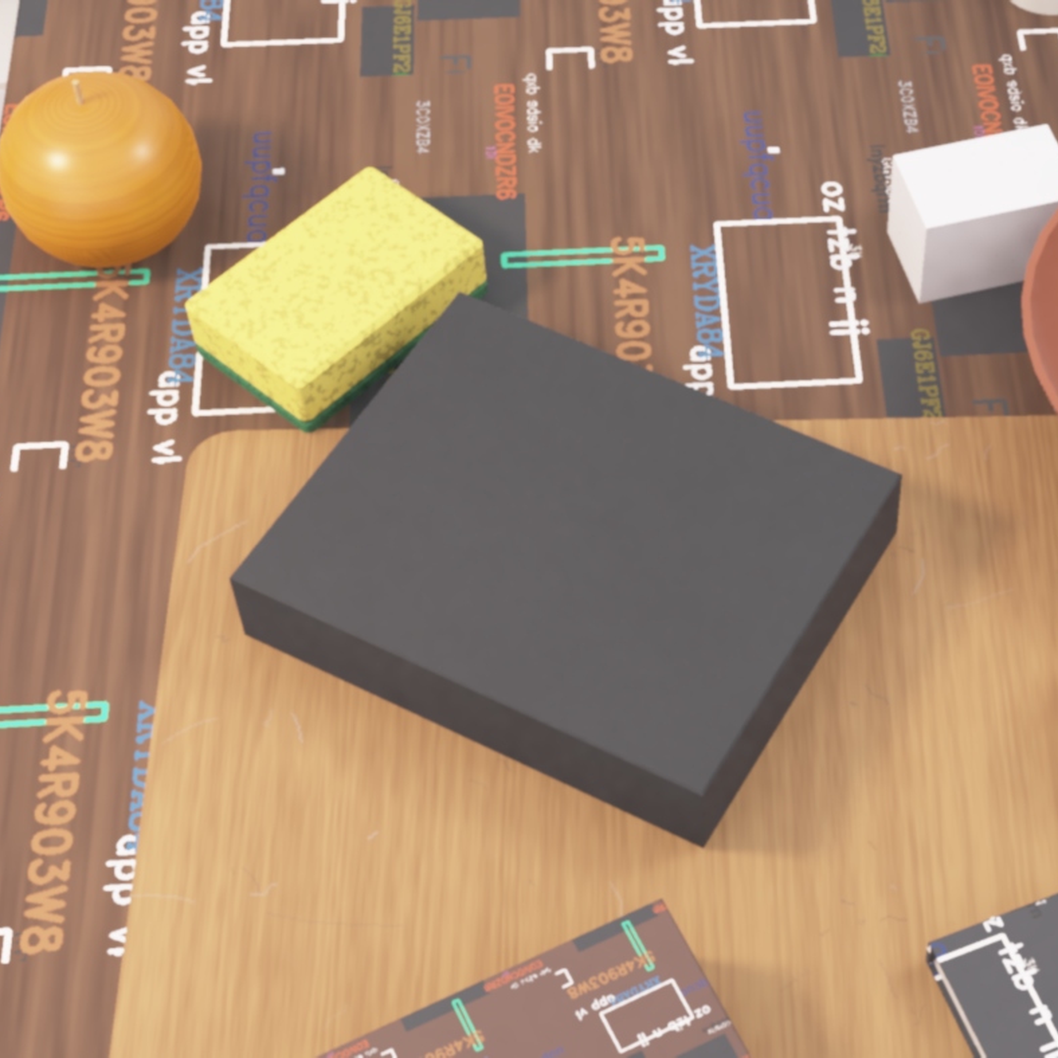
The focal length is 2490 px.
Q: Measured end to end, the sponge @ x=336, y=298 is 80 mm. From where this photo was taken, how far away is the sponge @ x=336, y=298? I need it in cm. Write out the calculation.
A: Actual size ≈ 8.0 cm (your figure)
Edges: (233, 380), (441, 213)
Apparent size = sqrt((441 - 233)^2 + (380 - 213)^2) = 267 px
Depth = focal length * actual size / apparent size = 2490 * 8.0 / 267 = 74.6 cm
